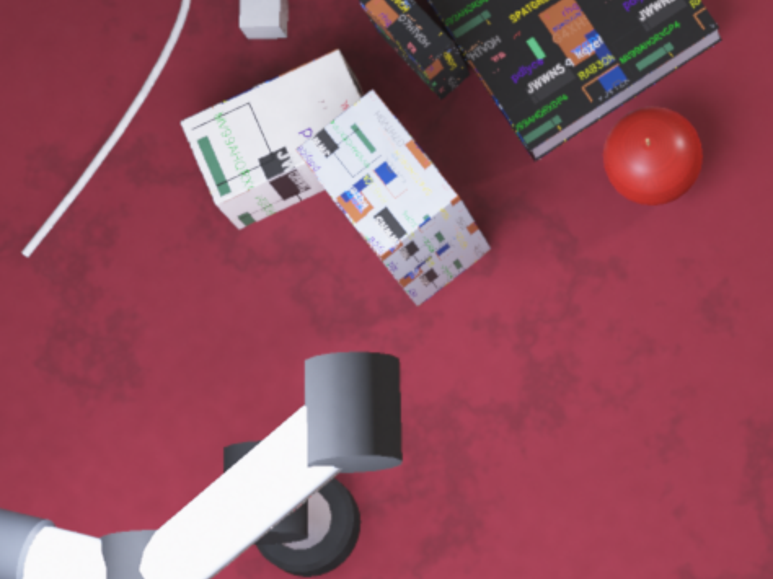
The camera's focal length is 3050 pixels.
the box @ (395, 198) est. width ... 0.06 meters.
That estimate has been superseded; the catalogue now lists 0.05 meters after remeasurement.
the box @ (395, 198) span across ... 0.05 meters.
